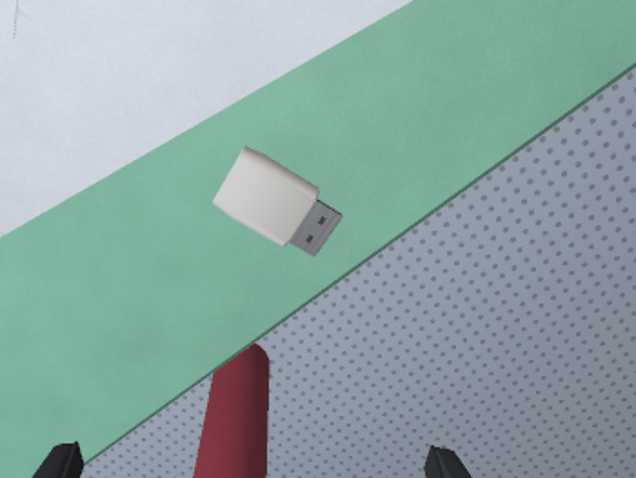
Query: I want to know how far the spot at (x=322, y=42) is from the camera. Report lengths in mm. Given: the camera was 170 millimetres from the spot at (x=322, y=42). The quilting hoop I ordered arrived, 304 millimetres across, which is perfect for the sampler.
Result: 170
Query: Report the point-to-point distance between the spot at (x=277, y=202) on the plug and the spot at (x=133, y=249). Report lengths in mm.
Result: 56
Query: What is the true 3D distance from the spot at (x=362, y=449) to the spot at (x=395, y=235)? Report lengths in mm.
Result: 1055
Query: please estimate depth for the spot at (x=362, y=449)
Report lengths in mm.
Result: 1141
